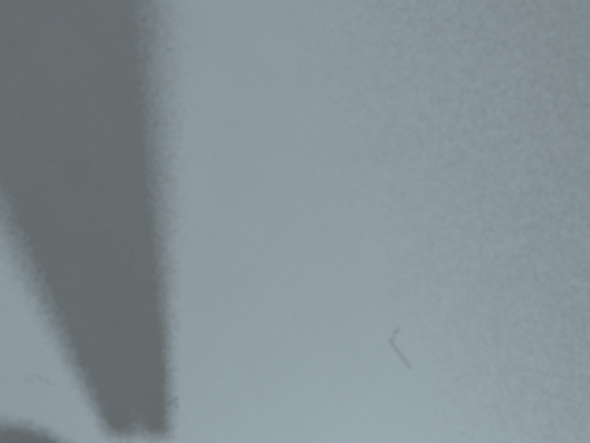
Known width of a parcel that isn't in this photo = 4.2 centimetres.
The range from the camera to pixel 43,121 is 14.8 centimetres.
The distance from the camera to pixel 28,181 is 14.8 centimetres.
